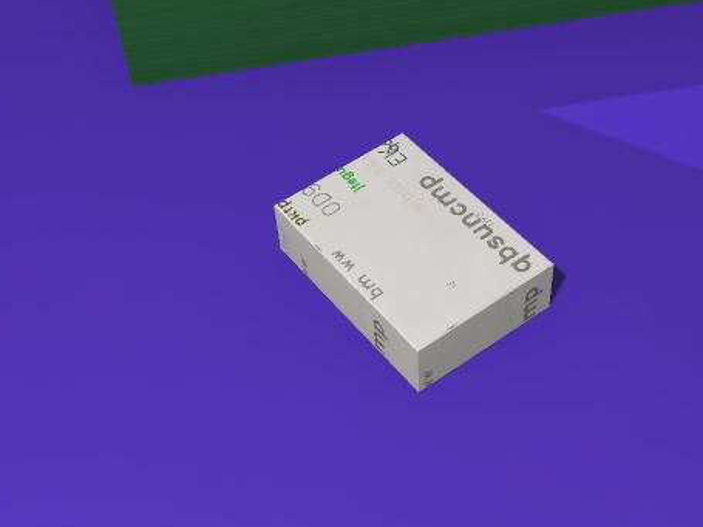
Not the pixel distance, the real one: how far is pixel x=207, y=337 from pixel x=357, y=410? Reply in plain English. ~7 cm
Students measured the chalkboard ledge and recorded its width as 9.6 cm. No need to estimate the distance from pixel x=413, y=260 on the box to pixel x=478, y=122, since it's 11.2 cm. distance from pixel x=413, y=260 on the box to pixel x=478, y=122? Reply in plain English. Using the given value, 11.2 cm.
